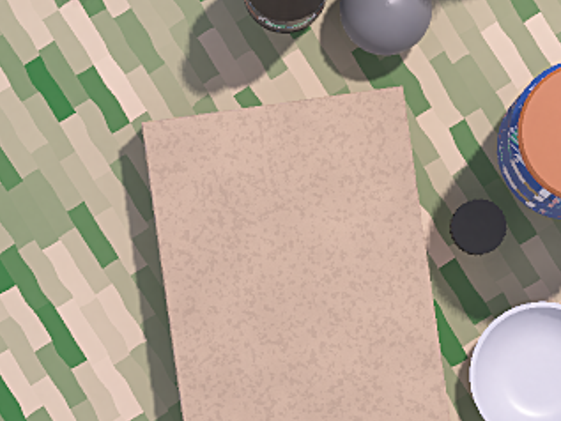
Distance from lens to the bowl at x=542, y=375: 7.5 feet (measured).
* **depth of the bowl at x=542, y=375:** 7.5 feet
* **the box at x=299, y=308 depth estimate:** 7.4 feet
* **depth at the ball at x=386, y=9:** 7.4 feet
